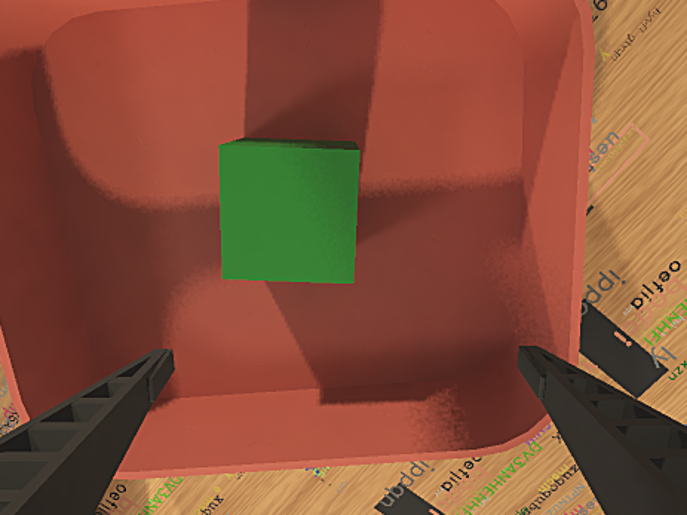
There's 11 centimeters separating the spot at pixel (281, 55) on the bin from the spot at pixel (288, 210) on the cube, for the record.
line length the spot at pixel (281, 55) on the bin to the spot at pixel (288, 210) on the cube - 11 centimeters
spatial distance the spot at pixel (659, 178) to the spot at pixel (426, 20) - 18.7 centimeters
